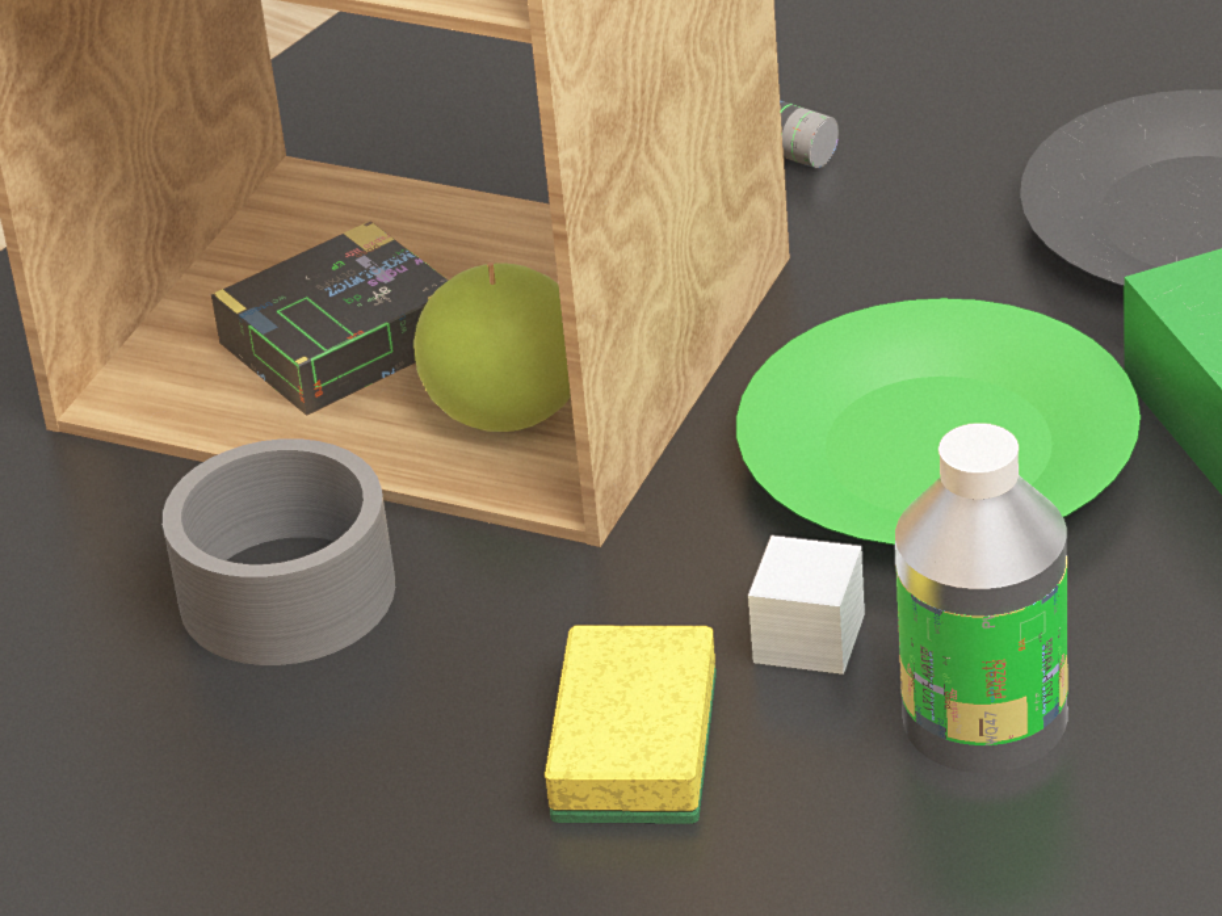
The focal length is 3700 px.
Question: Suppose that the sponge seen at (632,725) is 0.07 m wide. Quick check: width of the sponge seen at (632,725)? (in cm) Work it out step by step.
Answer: Physical span = 7.0 cm, as given
There's nothing to calculate: the width is 7.0 cm.
